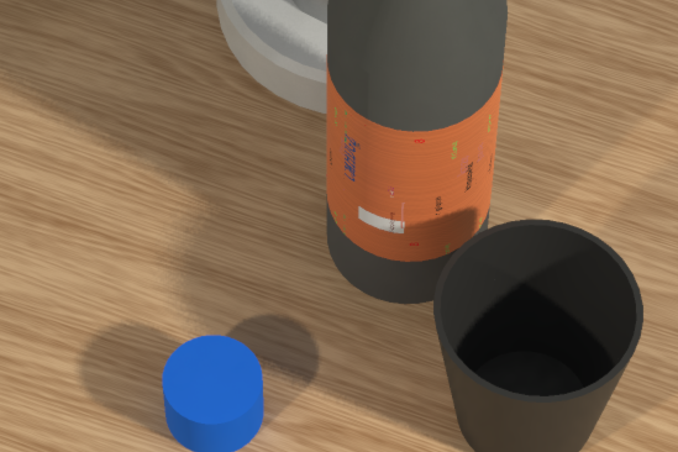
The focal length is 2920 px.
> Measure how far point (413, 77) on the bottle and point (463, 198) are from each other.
0.4 feet
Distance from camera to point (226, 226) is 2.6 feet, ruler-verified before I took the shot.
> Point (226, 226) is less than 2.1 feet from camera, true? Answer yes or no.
no
